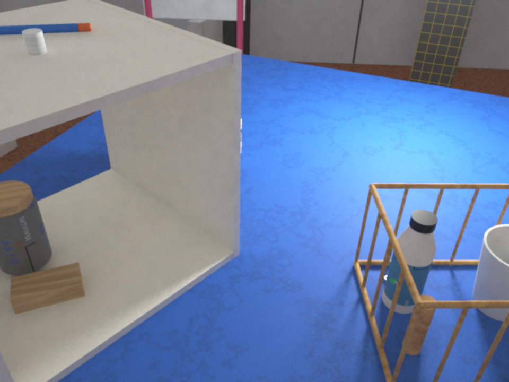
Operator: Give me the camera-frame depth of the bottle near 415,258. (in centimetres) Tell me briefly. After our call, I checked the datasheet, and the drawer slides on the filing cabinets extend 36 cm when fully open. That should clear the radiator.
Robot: 56.6 centimetres from the camera.
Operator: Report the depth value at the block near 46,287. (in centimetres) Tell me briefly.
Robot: 59.7 centimetres from the camera.
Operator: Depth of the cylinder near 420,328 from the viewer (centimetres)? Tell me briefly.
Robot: The camera is 54.2 centimetres from the cylinder near 420,328.
